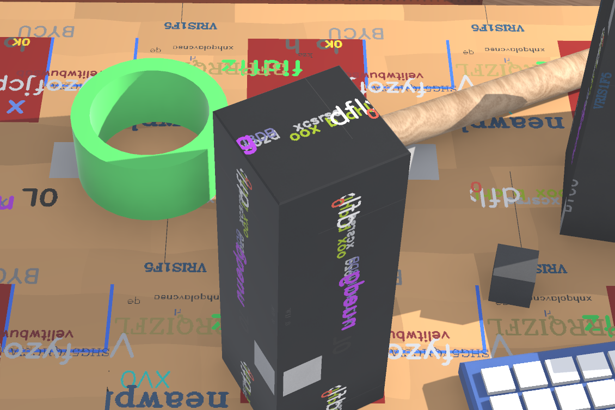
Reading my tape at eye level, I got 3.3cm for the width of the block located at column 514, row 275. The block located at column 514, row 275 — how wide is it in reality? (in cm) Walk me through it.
Real size ≈ 3.3 cm (from the question)
So the width is 3.3 cm.
